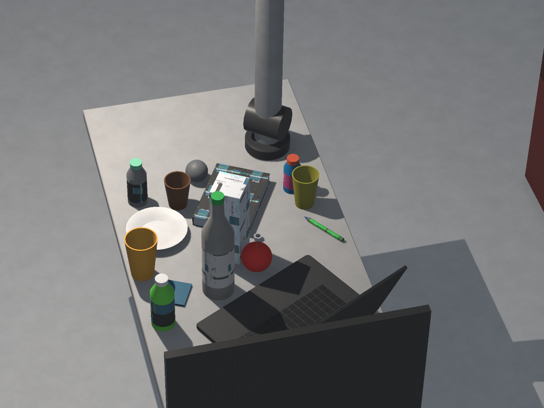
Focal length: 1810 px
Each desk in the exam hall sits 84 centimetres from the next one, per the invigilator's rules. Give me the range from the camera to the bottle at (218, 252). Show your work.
Actual size ≈ 7.4 cm
Opposite edges: (201, 245), (233, 245)
Size in the image = 233 − 201 = 32 px
Depth = focal length × actual size ÷ size in the image = 1810 × 7.4 ÷ 32 = 418.6 cm
